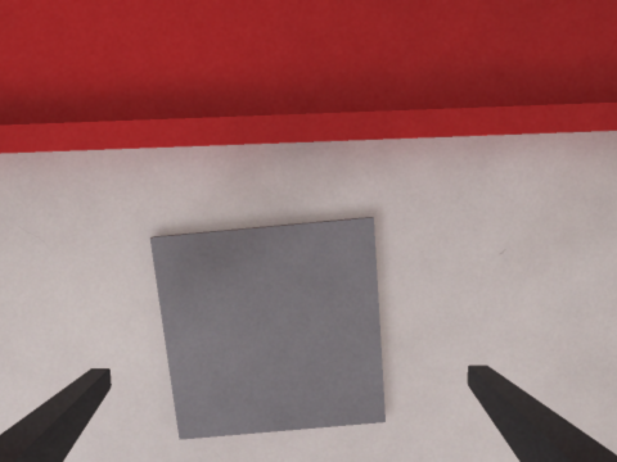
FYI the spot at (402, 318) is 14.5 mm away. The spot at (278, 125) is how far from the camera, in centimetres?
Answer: around 12.1 cm
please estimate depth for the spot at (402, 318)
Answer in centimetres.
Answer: Roughly 14.5 cm. The 14.5 mm figure must have the wrong number or unit.
